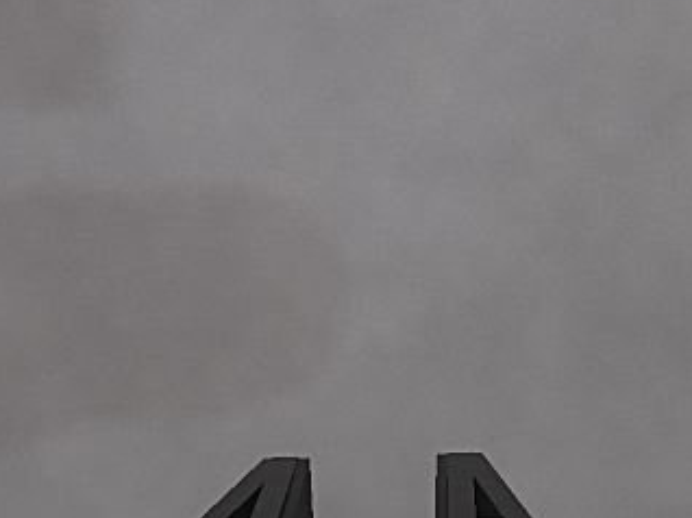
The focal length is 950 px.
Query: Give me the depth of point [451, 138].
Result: about 25.2 cm
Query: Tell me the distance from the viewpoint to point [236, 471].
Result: about 29 cm
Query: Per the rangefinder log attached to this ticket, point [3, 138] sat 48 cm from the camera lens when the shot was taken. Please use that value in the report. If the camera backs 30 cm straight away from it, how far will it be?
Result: 78 cm
